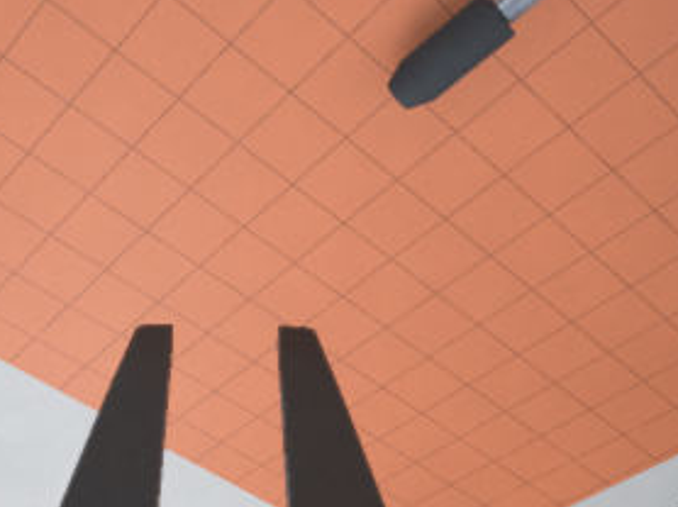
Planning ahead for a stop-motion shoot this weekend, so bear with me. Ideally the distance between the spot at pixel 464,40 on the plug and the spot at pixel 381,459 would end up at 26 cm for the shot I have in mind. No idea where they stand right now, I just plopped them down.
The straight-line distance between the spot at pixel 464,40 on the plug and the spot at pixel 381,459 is 20.8 cm.
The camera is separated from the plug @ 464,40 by 21.6 cm.
